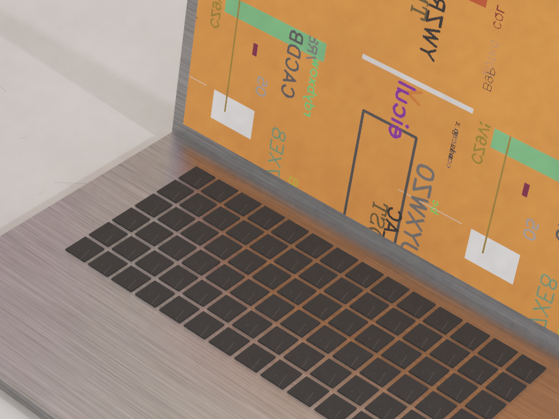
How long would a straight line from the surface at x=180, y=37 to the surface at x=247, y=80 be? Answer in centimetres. 18 centimetres
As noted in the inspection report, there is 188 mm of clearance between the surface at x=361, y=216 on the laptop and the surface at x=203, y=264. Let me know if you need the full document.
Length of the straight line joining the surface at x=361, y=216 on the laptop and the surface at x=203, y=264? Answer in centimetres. 18.8 centimetres
